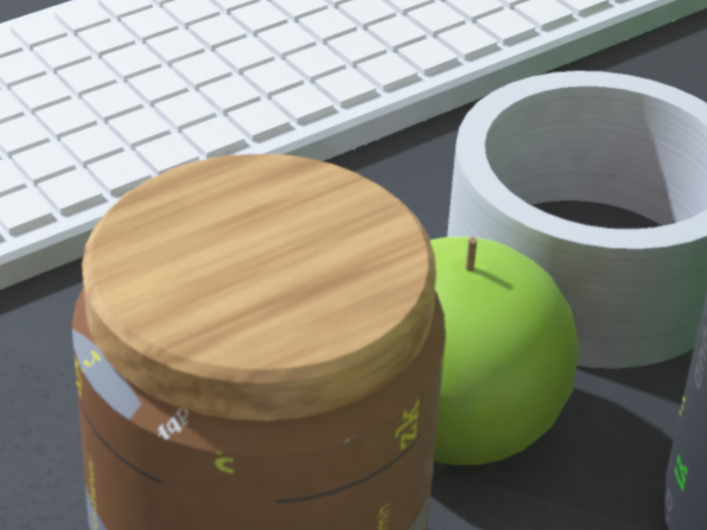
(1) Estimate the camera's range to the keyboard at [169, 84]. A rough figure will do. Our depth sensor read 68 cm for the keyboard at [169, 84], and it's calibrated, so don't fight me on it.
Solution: 68 cm
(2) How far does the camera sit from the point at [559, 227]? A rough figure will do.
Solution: about 56 cm
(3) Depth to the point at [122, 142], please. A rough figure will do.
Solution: about 65 cm
